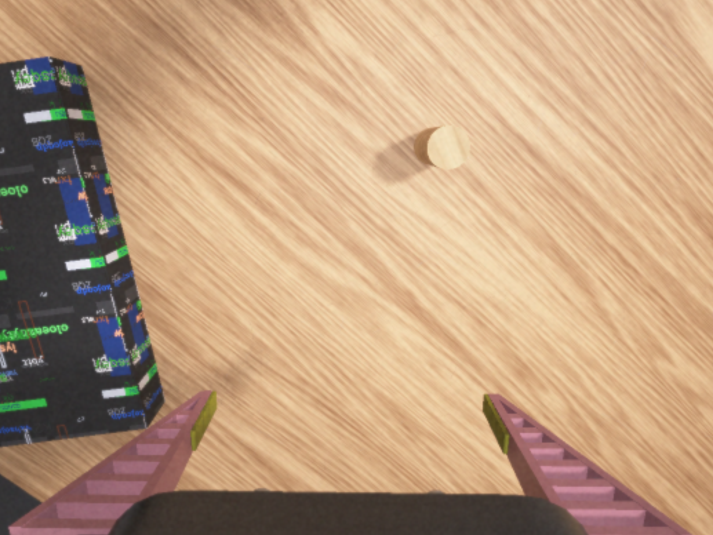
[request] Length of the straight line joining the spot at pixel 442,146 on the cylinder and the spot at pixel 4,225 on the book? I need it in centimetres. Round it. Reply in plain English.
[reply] Straight-line distance, the spot at pixel 442,146 on the cylinder to the spot at pixel 4,225 on the book: 26 cm.
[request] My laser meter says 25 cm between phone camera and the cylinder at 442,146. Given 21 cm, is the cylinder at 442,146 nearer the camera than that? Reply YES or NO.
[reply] NO
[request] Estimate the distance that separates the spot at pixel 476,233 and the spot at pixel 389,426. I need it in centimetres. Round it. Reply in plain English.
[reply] The vector from the spot at pixel 476,233 to the spot at pixel 389,426 has a length of 15 cm.
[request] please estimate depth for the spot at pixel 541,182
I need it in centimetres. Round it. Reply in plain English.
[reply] The distance between the lens and the spot at pixel 541,182 is 30 cm.
